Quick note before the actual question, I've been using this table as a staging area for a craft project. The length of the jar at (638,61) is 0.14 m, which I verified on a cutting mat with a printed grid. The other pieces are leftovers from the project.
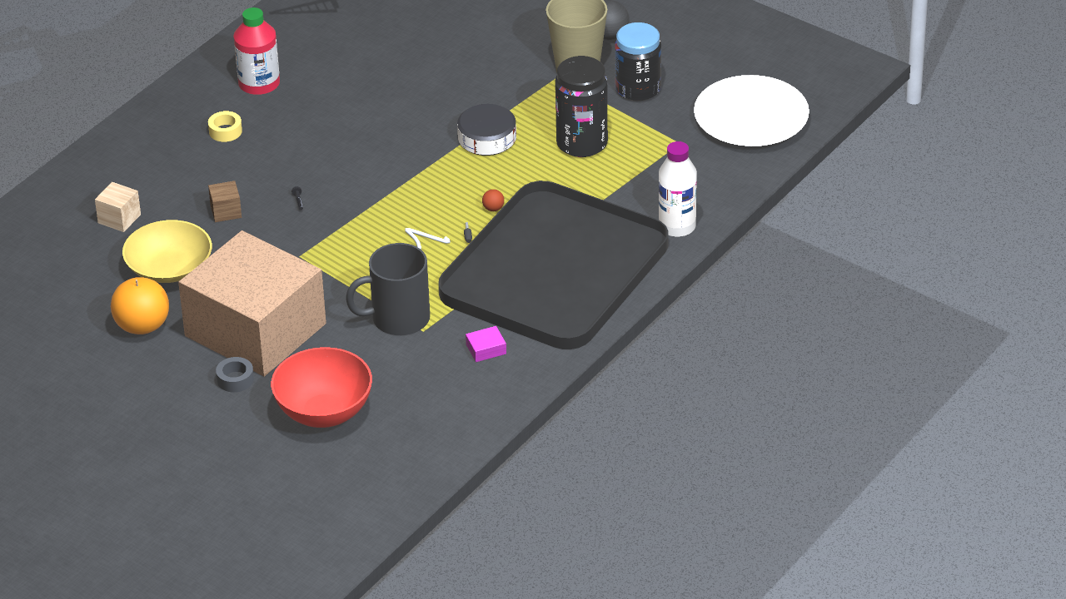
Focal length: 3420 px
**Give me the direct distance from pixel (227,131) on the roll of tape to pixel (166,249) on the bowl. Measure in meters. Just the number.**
0.32

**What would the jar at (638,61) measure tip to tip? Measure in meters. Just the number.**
0.14

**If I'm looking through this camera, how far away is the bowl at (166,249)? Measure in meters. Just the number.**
5.9

